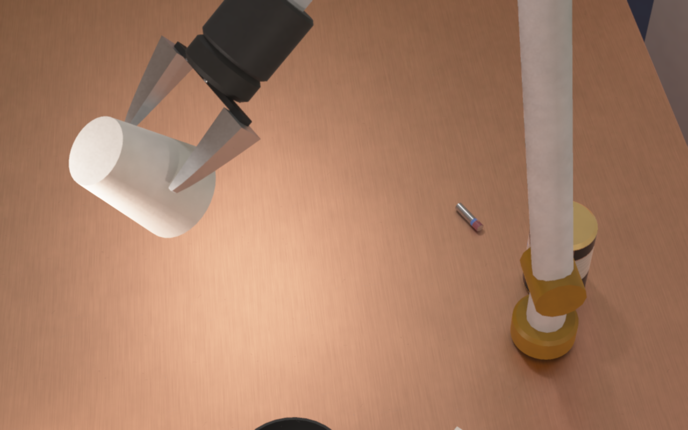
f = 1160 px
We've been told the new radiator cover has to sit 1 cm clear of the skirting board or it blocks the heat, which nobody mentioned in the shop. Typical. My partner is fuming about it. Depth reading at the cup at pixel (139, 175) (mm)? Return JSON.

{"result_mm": 963}

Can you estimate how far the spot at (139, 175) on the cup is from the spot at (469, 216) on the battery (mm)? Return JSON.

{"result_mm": 569}

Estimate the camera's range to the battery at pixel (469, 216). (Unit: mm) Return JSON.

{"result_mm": 1429}

